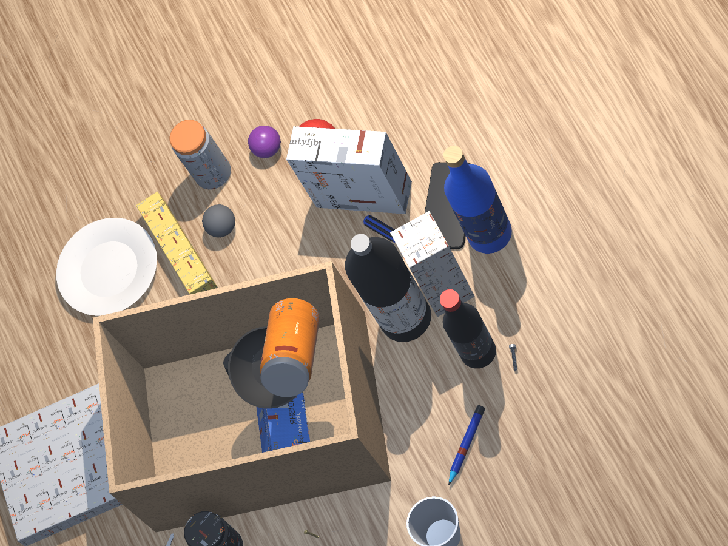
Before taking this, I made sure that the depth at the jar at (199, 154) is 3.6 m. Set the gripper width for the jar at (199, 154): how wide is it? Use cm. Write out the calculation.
Distance from the camera: about 360.0 cm (as stated)
Opposite edges: (184, 165), (215, 143)
Span in the image = sqrt((215 - 184)^2 + (165 - 143)^2) = 38 px
Focal length: about 2120 px
Actual span = distance from the camera * span in the image / focal length = 360.0 * 38 / 2120 = 6.5 cm
